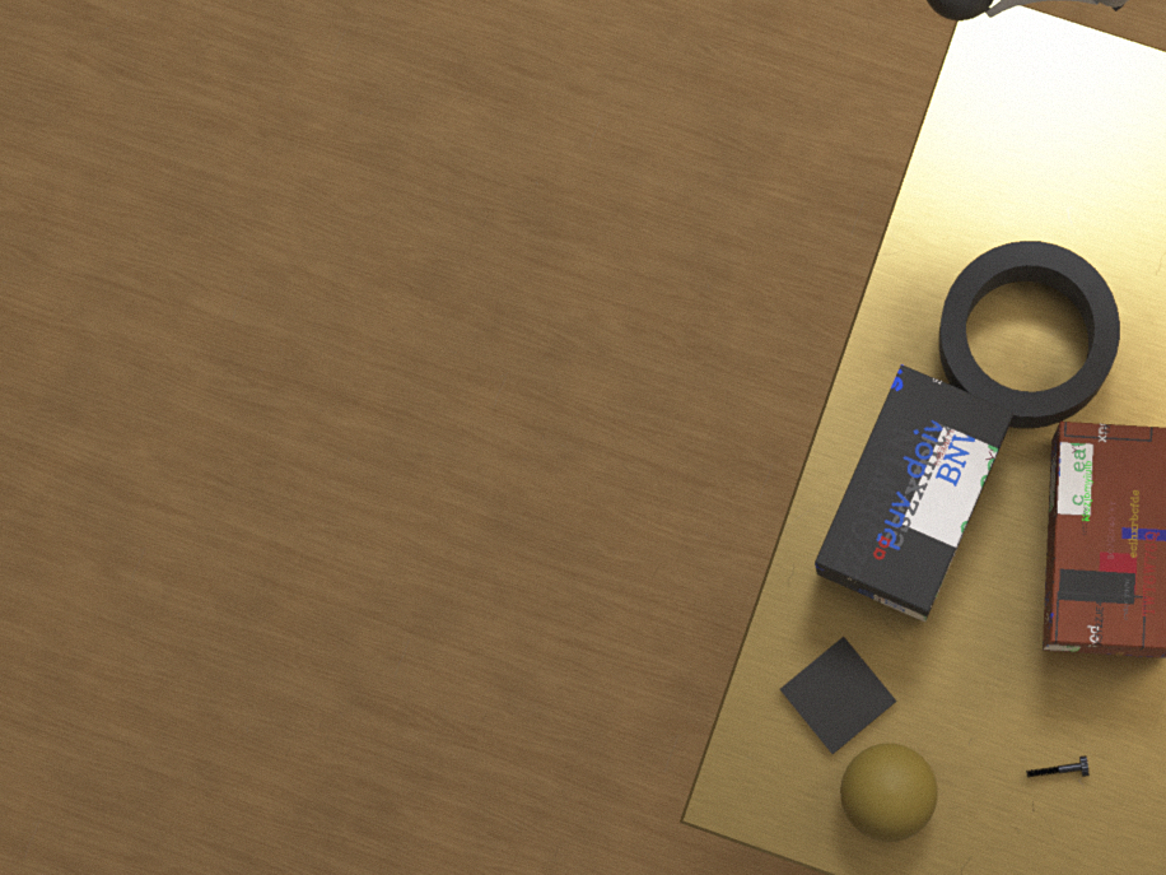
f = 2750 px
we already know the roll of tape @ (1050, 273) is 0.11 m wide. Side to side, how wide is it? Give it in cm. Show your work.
True size = 11.0 cm (from the question)
No estimate is needed, so the answer is 11.0 cm.
